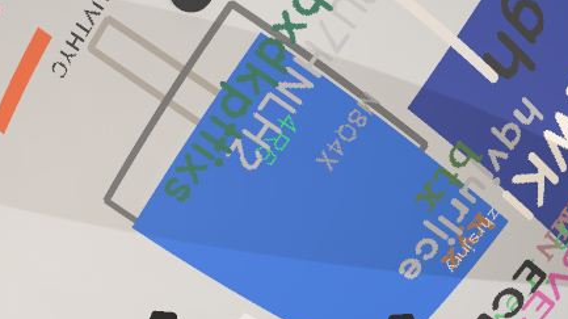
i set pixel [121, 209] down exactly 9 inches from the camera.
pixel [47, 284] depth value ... 9 inches
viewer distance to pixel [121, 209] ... 9 inches
